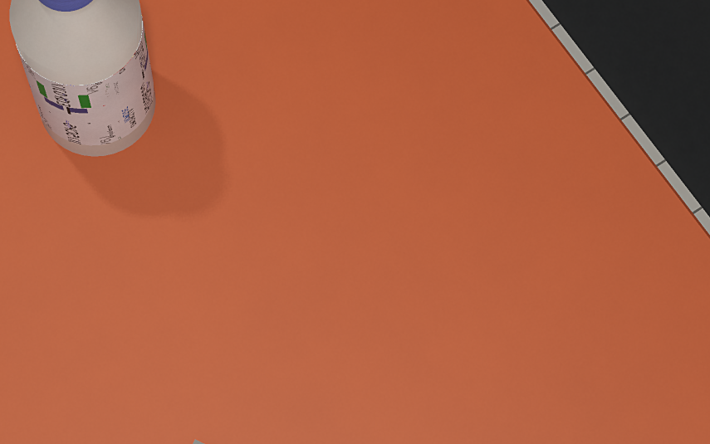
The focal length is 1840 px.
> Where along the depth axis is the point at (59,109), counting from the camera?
Roughly 33.4 in.
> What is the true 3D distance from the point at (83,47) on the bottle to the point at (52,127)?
3.8 in or so.
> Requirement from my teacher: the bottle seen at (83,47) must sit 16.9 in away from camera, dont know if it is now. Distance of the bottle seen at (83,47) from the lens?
Approximately 31.3 in.
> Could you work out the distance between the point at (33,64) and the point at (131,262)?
4.7 in or so.
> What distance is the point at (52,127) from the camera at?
Maybe 34.7 in.
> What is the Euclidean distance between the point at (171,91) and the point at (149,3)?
I get 2 in.
